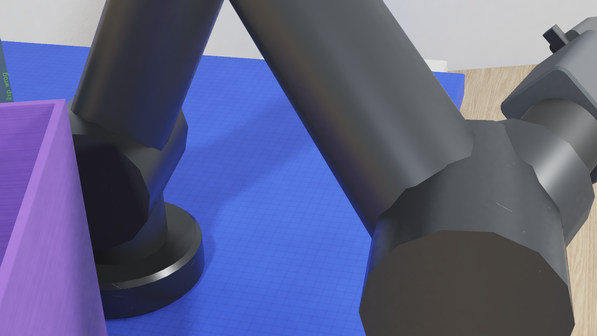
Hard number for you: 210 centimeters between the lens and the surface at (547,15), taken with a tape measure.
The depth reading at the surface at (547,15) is 210 centimeters.
